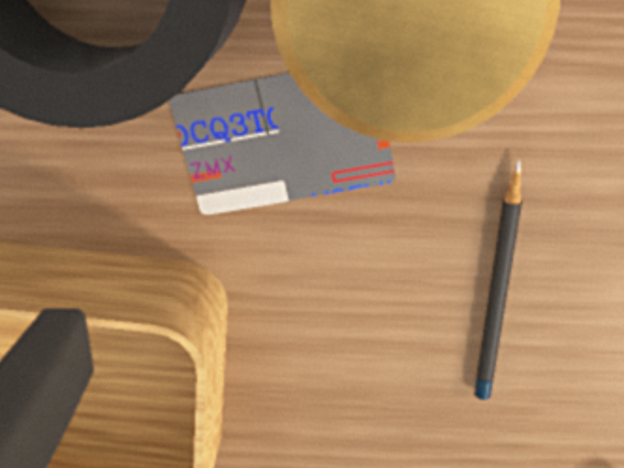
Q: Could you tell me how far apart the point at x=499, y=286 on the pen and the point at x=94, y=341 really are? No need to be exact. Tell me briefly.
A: Approximately 19 centimetres.
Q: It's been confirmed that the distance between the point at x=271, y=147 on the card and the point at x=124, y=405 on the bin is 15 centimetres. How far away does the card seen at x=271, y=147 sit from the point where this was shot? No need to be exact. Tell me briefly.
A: 30 centimetres from the camera.
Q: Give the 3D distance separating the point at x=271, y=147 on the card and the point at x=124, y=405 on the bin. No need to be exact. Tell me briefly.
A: 15 centimetres
